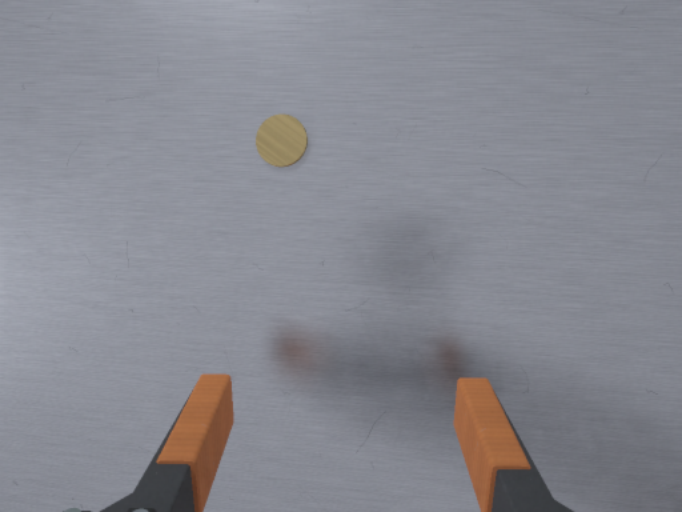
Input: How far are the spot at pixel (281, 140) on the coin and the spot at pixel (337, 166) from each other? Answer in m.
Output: 0.026 meters
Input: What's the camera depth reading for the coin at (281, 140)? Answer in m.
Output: 0.219 meters
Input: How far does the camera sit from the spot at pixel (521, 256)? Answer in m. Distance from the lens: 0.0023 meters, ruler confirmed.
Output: That 0.0023 meters doesn't fit this picture. I'd estimate 0.209 meters.
